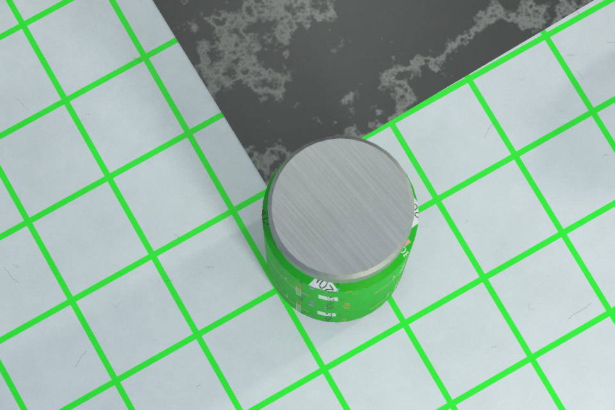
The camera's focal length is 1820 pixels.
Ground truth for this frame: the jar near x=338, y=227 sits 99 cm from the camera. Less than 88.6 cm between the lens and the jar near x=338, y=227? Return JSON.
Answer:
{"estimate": false}
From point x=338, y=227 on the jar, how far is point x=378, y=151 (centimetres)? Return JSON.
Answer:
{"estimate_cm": 4.8}
